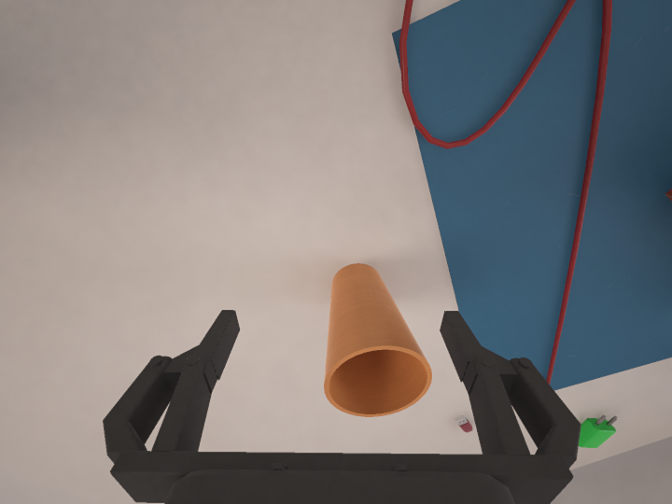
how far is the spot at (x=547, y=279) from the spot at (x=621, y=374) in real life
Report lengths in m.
0.221 metres
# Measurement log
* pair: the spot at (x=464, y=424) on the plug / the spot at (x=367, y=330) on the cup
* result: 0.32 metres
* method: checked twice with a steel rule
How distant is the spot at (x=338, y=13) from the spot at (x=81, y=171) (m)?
0.205 metres
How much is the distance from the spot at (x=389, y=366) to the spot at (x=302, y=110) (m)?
0.194 metres
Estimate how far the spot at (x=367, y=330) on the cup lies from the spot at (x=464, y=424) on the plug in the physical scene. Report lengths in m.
0.32 metres
